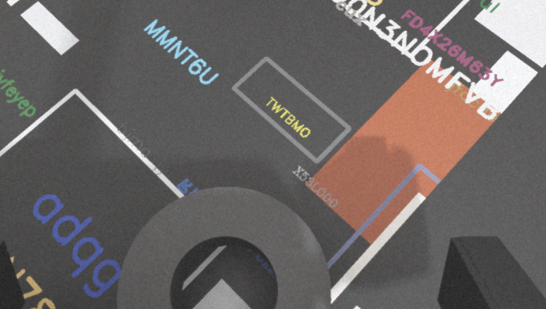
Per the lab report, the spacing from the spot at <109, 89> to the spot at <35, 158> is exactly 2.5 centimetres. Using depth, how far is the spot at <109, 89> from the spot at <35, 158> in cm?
2.5 centimetres
